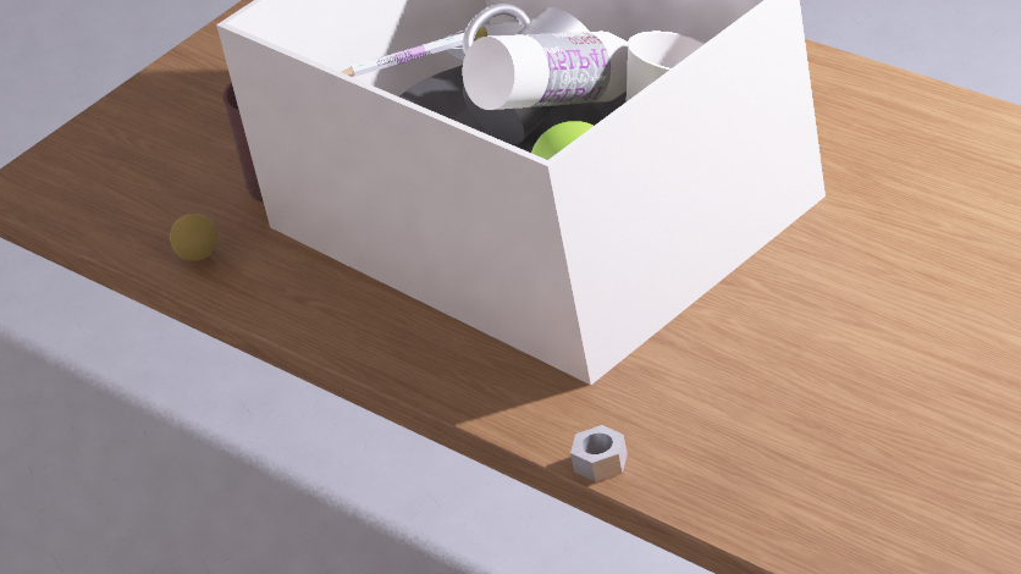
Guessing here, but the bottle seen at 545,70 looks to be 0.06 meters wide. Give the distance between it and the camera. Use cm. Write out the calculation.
Real size: about 5.8 cm
Edges: (544, 34), (547, 105)
Size in pixels = sqrt((547 - 544)^2 + (105 - 34)^2) = 71 px
Focal length: about 2880 px
Depth = focal length * real size / size in pixels = 2880 * 5.8 / 71 = 235.3 cm
